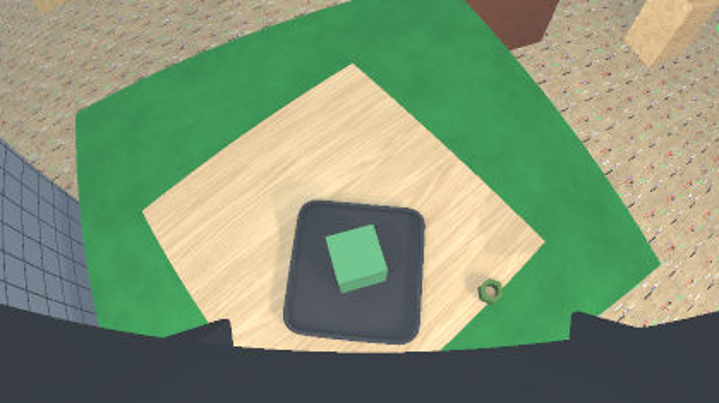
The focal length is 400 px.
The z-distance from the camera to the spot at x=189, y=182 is 514 mm.
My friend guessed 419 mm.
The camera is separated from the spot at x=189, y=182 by 514 mm.
